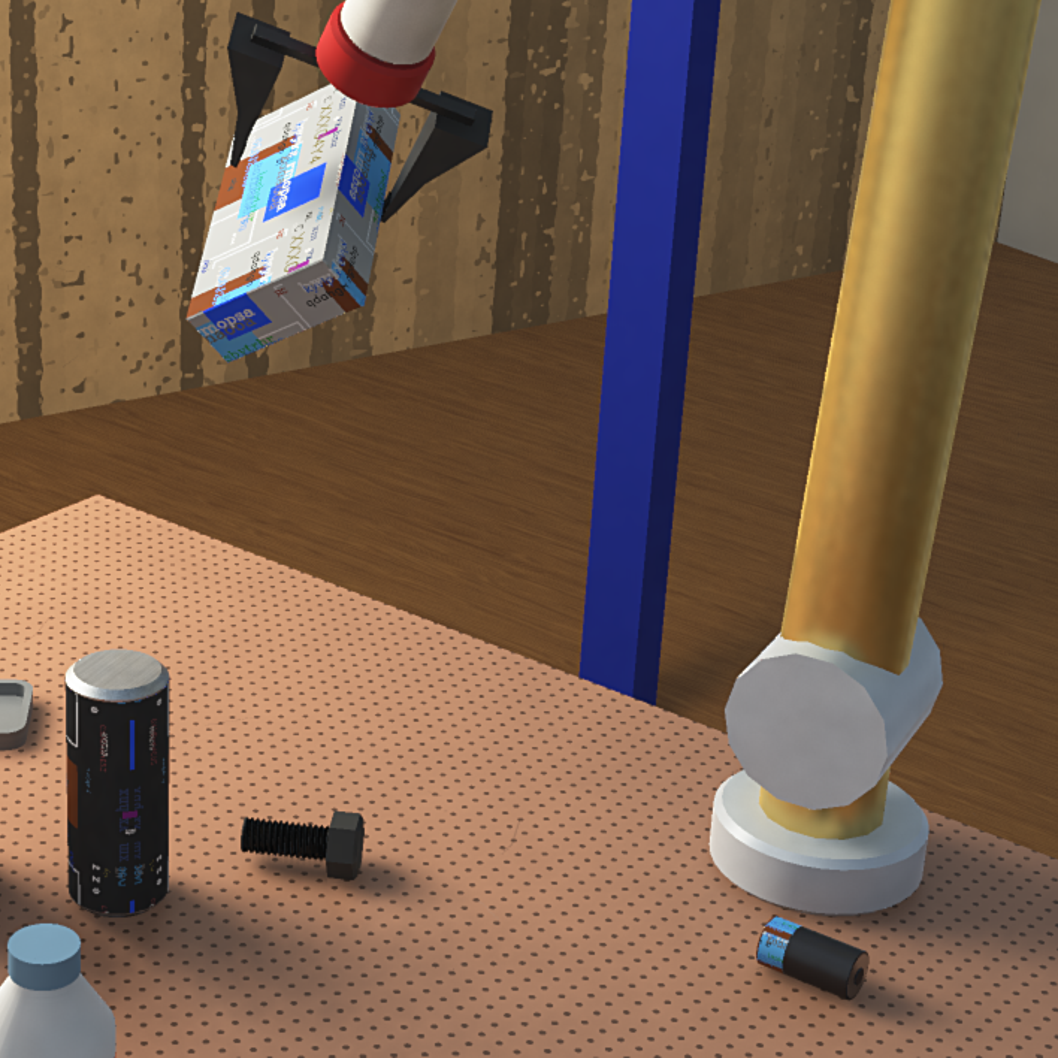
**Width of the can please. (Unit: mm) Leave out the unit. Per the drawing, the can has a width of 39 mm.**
39

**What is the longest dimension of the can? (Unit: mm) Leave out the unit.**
107

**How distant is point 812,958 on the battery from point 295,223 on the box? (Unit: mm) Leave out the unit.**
362

